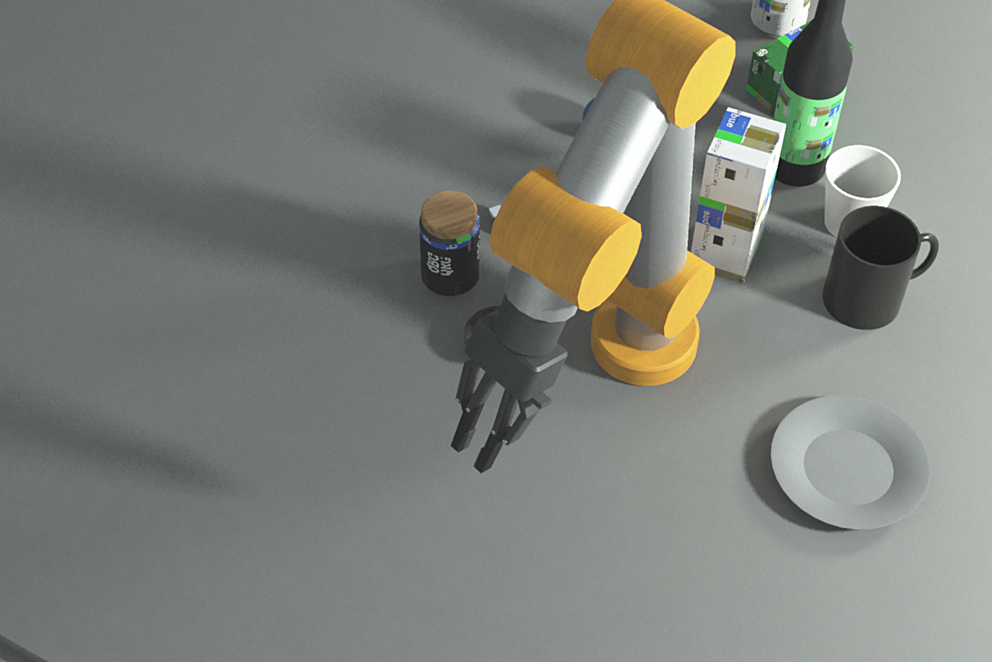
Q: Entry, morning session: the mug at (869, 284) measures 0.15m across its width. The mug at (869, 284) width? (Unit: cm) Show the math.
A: Real span = 15.0 cm, as given
So the width is 15.0 cm.
